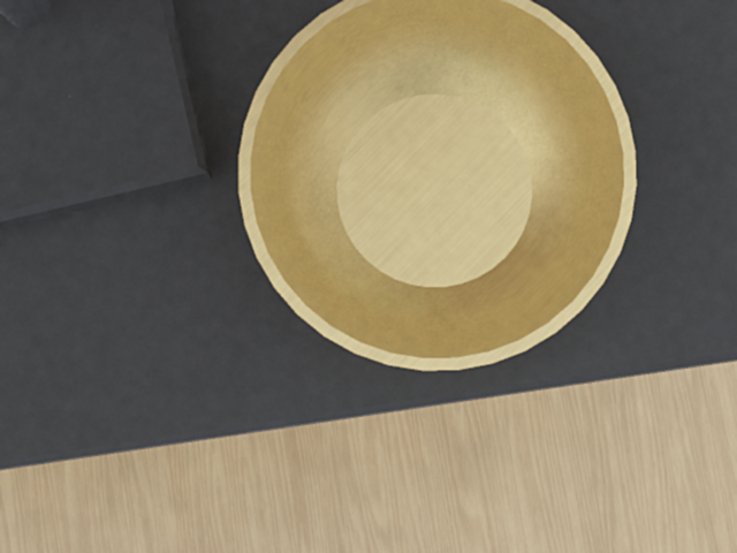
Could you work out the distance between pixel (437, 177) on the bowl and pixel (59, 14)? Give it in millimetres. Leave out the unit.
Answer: 111
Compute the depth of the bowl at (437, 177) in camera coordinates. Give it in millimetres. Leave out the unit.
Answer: 448
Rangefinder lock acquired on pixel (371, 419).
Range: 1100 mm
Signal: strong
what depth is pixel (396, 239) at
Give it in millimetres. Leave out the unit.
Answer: 435
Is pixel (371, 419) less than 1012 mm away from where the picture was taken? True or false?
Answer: false
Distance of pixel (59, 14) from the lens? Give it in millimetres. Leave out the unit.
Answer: 432
